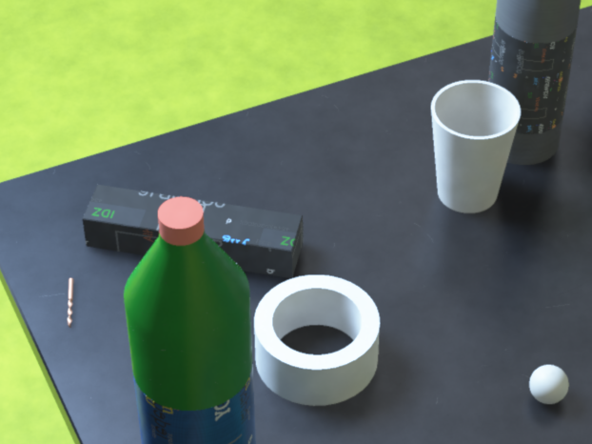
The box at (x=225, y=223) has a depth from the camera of 57.1 inches.
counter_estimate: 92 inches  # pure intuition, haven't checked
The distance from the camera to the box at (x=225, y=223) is 57.1 inches.
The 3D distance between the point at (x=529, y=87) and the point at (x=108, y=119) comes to 64 inches.
